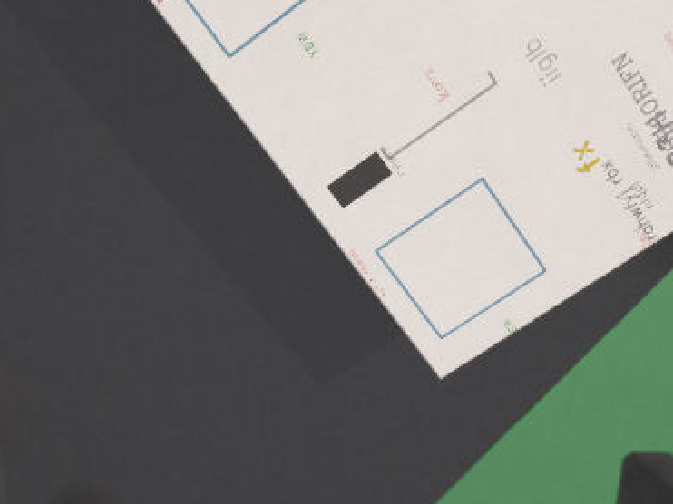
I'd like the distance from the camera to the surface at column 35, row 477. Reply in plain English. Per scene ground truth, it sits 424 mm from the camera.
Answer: Measured from the camera, the surface at column 35, row 477 is 424 mm away.
